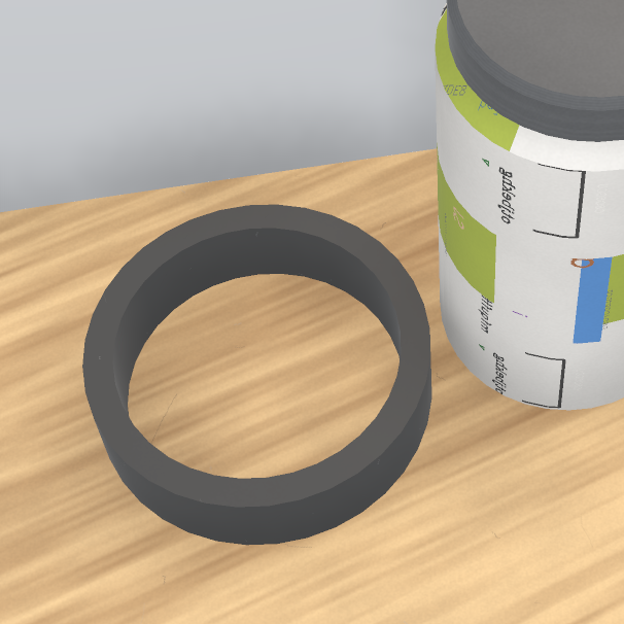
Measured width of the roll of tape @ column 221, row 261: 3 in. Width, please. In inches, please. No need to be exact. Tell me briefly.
Edge to edge, the roll of tape @ column 221, row 261 spans 3 in.

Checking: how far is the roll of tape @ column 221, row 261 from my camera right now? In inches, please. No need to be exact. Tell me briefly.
The distance between the lens and the roll of tape @ column 221, row 261 is 16 in.

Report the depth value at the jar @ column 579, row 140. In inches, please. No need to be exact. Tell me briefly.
The distance from the camera to the jar @ column 579, row 140 is 12 in.

